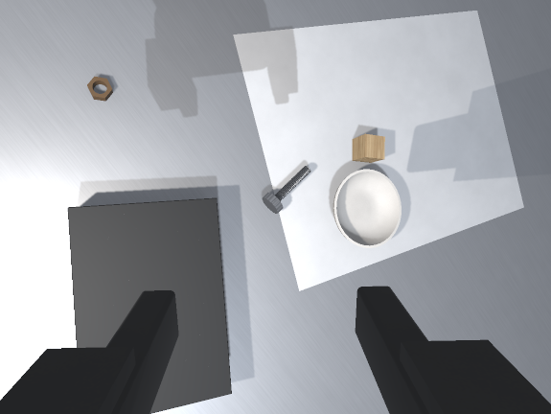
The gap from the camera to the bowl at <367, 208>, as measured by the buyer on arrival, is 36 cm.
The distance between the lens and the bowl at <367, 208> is 36 cm.
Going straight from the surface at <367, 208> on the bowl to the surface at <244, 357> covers 18.2 cm.
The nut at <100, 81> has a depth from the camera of 27.5 cm.
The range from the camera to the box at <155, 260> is 25.7 cm.
